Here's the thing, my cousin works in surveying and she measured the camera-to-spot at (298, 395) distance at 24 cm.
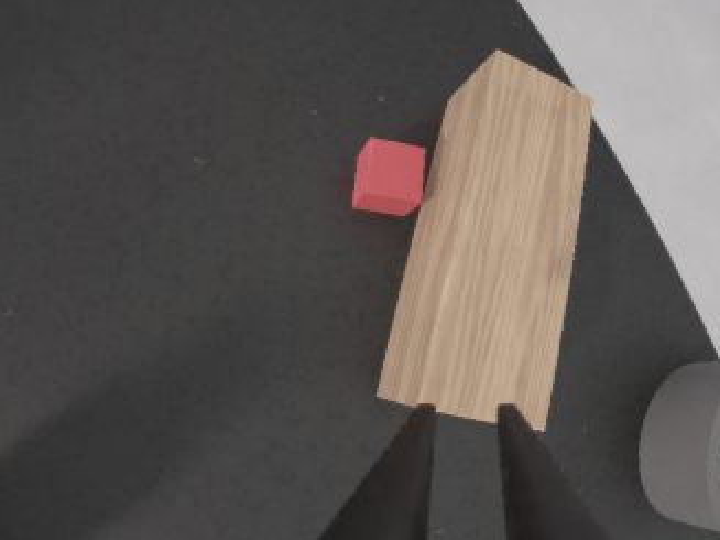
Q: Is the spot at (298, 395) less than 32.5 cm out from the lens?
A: yep
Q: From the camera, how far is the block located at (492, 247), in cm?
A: 20.7 cm
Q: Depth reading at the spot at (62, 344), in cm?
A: 21.7 cm
